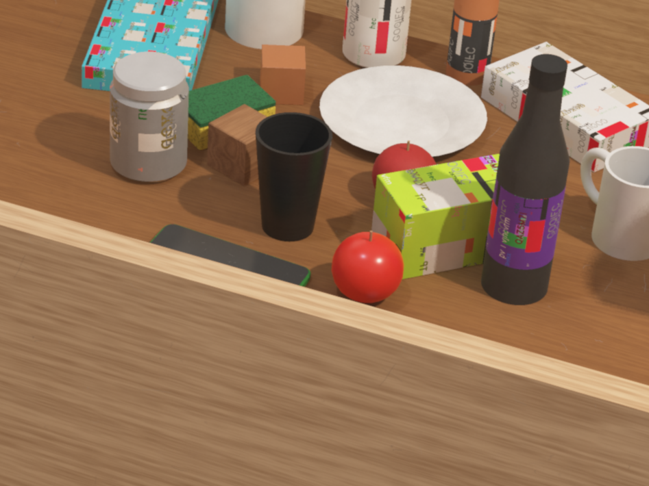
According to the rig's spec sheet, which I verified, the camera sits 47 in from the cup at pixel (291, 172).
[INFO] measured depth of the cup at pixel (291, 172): 47 in
